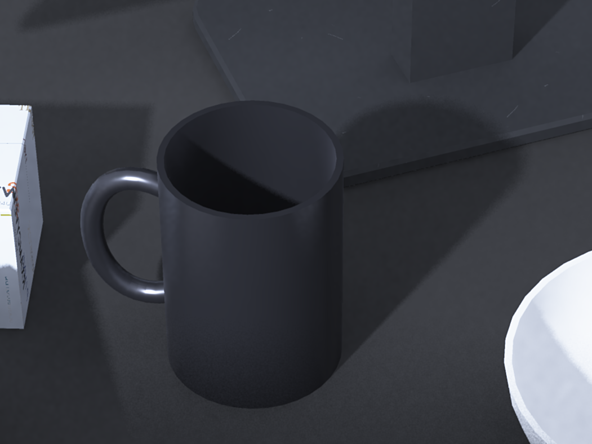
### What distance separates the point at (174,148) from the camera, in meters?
about 1.015 metres

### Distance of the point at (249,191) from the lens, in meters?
about 1.056 metres

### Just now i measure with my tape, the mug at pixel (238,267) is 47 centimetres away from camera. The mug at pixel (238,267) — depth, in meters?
0.47 metres

